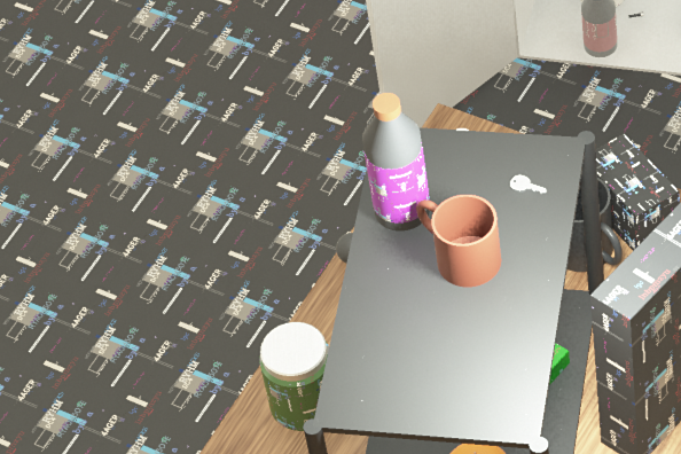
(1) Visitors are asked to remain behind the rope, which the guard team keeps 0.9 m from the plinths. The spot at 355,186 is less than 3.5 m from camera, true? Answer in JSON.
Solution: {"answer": false}
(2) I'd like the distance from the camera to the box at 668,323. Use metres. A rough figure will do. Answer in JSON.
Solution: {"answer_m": 3.3}
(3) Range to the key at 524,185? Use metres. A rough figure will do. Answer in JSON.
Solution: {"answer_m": 3.4}
